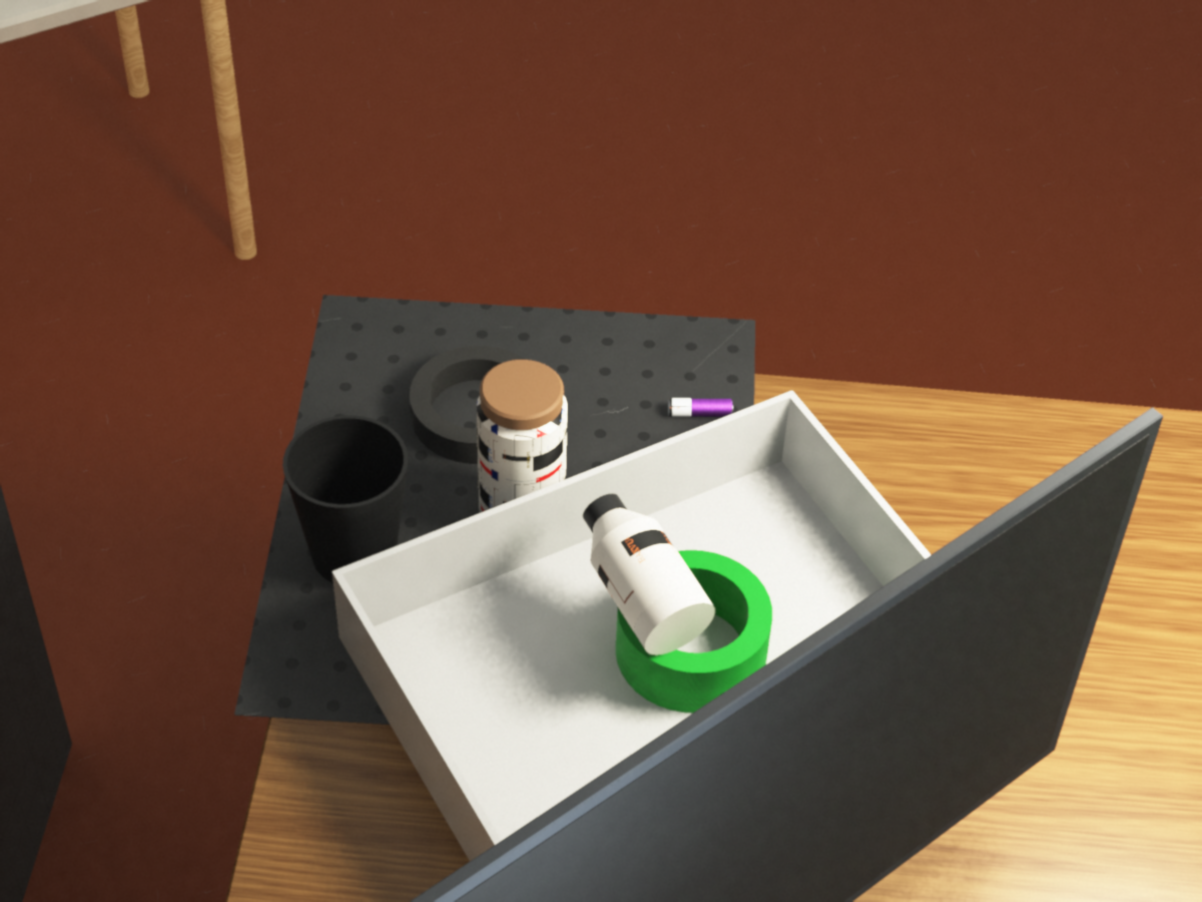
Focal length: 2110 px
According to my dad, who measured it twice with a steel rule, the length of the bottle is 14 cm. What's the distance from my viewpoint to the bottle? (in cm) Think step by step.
Real span = 14.0 cm (from the question)
Edges: (595, 499), (688, 642)
Span in pixels = √((688 - 595)² + (642 - 499)²) = 171 px
Depth = focal length × real span / span in pixels = 2110 × 14.0 / 171 = 172.7 cm
